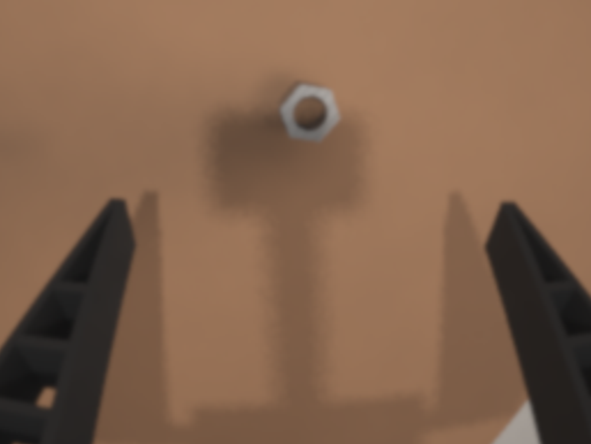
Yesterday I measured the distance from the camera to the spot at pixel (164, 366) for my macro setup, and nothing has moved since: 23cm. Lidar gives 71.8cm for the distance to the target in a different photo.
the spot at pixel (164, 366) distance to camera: 23cm
